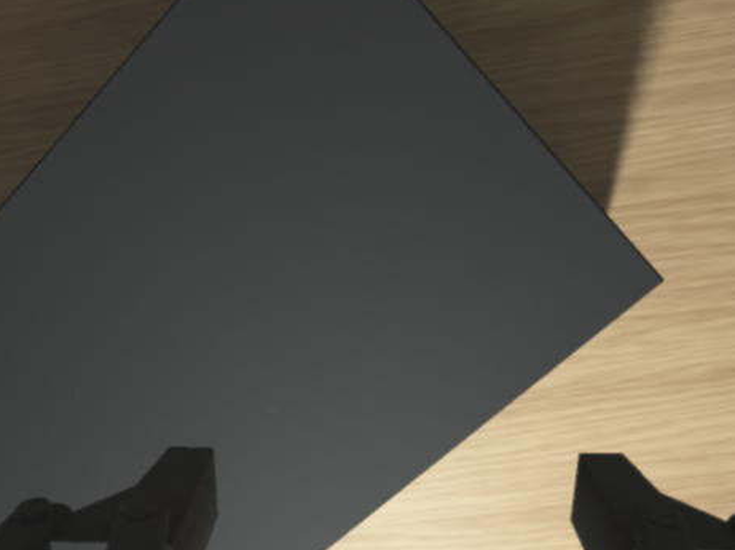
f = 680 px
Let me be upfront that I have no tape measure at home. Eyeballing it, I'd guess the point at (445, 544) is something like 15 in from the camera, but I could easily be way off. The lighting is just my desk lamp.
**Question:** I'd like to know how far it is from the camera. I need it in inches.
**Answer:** 11.4 in

